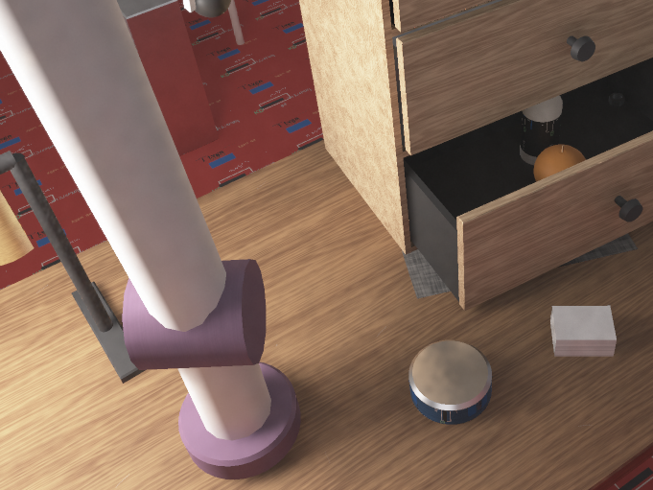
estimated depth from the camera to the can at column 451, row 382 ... 30.9 inches
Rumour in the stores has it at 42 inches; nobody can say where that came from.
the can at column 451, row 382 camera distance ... 30.9 inches
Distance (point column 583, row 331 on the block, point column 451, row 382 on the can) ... 6.1 inches
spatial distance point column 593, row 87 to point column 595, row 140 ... 4.3 inches
